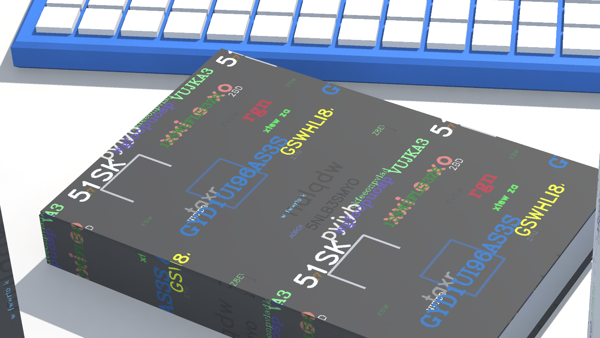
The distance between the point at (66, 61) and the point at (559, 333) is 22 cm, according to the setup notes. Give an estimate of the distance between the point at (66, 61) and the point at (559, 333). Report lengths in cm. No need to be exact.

22

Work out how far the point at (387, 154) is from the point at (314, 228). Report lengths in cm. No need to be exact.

4

